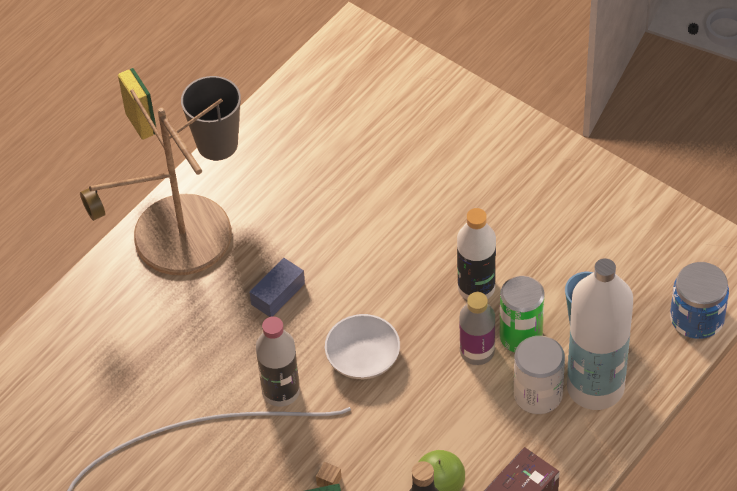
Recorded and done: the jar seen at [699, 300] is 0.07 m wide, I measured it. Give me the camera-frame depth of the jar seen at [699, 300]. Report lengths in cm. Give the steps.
Actual span ≈ 7.0 cm (your figure)
Edges: (672, 296), (726, 304)
Apparent span = √((726 - 672)² + (304 - 296)²) = 55 px
Focal length ≈ 2290 px
Distance = focal length · actual span / apparent span = 2290 · 7.0 / 55 = 291.5 cm
